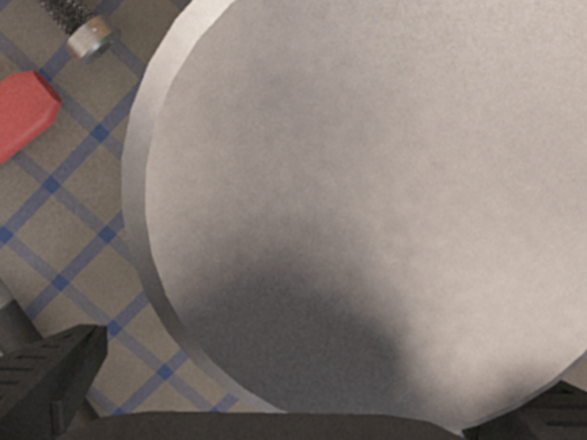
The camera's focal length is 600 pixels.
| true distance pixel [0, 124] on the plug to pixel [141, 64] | 44 millimetres |
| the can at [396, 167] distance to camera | 75 millimetres |
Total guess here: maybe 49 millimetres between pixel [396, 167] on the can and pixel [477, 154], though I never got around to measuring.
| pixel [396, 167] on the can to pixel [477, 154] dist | 10 millimetres |
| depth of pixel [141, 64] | 176 millimetres |
